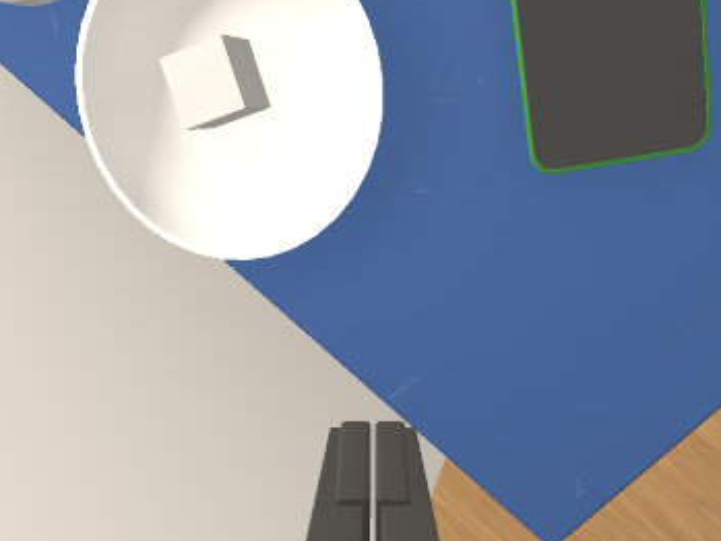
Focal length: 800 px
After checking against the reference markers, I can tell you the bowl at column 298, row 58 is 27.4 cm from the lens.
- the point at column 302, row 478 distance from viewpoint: 49.9 cm
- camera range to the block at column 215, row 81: 25.9 cm
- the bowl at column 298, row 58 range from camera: 27.4 cm
